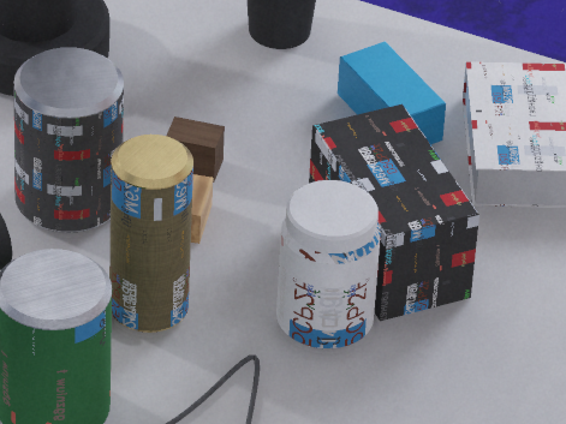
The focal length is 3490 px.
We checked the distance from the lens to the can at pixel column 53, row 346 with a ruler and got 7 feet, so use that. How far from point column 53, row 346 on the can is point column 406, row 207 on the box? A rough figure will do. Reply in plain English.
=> It comes to 1 foot.
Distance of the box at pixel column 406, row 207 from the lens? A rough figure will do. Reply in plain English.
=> 7 feet.
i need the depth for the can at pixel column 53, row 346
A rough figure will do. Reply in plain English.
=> I'll go with the given 7 feet.
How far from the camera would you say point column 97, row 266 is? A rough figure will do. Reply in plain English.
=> The camera is 7 feet from point column 97, row 266.
